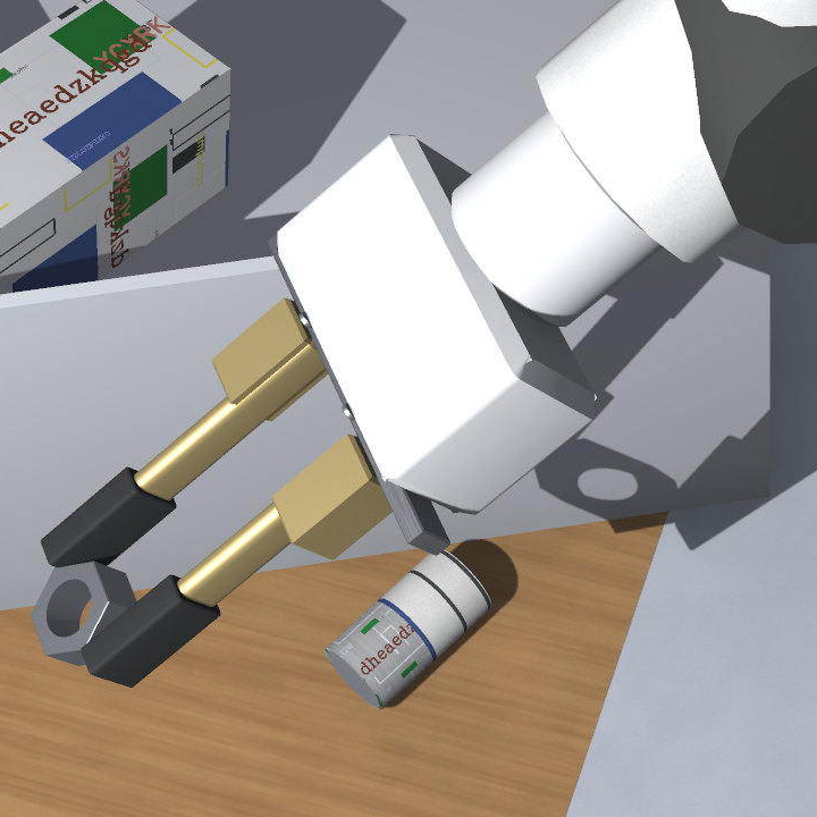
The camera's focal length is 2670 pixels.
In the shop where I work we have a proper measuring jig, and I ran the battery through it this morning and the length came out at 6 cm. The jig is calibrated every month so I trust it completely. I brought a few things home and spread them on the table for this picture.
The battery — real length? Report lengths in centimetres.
6 cm
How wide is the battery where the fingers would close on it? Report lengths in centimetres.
3 cm
